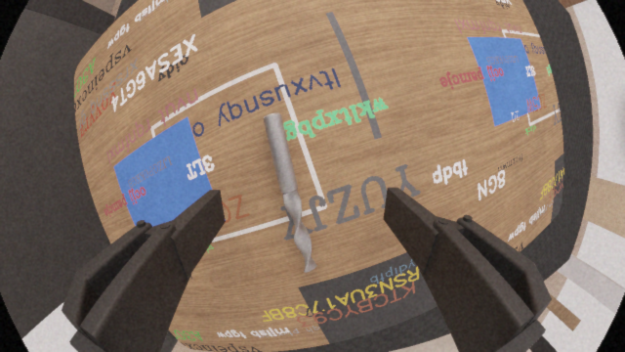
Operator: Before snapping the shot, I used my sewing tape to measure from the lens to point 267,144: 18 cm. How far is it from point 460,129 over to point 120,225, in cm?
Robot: I get 44.4cm.
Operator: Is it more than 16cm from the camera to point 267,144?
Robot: yes
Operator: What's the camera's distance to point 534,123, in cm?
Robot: 17.1cm from the camera.
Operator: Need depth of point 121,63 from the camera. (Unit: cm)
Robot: That's 15.8cm.
